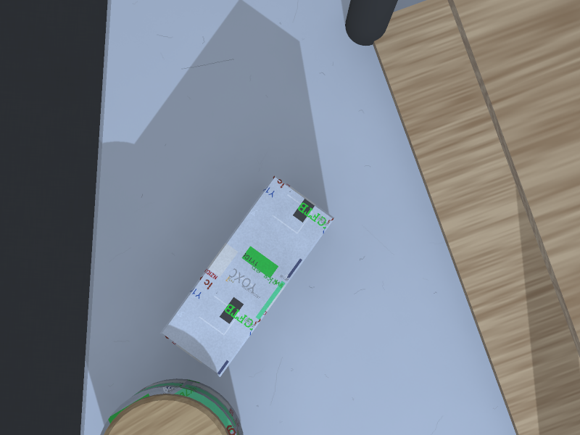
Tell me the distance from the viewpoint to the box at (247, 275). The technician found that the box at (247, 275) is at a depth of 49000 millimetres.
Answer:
About 778 millimetres, going by the photo. Is 49000 millimetres a typo?
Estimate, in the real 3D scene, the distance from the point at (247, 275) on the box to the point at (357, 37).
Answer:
133 millimetres
